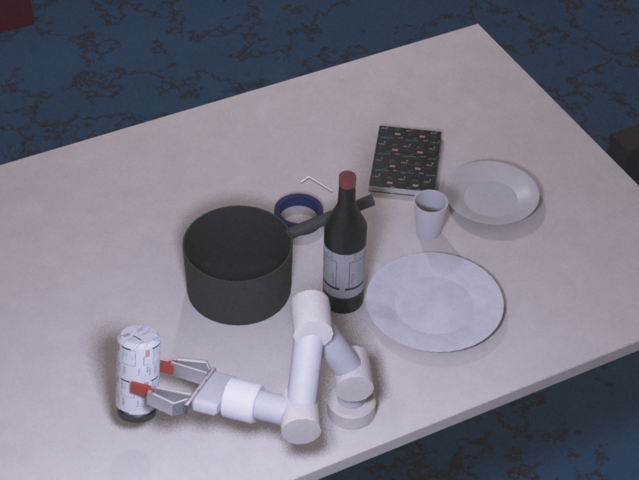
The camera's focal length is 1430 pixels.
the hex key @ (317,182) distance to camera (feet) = 9.4
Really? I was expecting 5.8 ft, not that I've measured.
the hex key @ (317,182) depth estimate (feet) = 9.4
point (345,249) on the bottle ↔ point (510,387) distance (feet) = 1.2
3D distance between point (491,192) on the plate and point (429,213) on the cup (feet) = 0.7
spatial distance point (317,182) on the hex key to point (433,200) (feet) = 0.8
